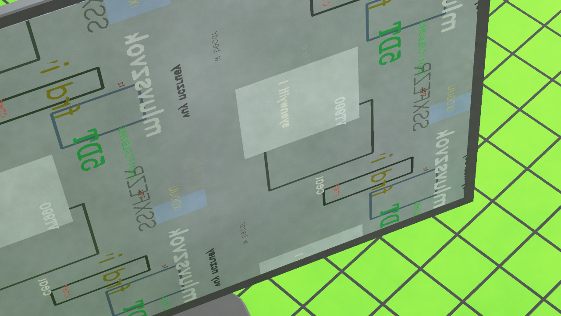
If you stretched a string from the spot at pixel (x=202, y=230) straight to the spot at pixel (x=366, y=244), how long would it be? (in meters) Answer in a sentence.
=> Going straight from the spot at pixel (x=202, y=230) to the spot at pixel (x=366, y=244) covers 0.294 m.
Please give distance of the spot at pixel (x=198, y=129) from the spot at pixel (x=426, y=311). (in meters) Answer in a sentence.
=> In the real scene, the spot at pixel (x=198, y=129) and the spot at pixel (x=426, y=311) are separated by 0.381 m, point to point.
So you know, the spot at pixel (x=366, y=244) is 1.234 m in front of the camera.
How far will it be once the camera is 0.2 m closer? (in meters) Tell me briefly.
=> Going by the figure you gave, it's 1.034 m.
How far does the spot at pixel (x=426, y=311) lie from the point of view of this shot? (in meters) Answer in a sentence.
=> In camera coordinates, the spot at pixel (x=426, y=311) has a depth of 1.191 m.
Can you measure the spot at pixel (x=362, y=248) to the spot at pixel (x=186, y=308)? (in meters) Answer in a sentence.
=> The vector from the spot at pixel (x=362, y=248) to the spot at pixel (x=186, y=308) has a length of 0.24 m.
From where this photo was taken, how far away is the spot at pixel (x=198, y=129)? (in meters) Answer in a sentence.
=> Seen from the camera, the spot at pixel (x=198, y=129) lies at a depth of 0.885 m.
